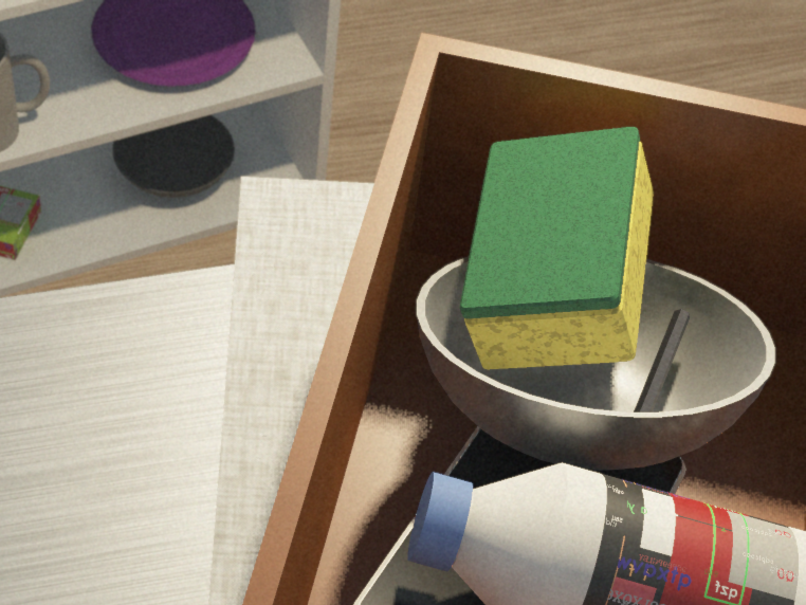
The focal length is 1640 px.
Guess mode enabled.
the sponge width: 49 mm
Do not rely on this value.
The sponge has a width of 64 mm.
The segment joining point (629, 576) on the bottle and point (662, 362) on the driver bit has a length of 136 mm.
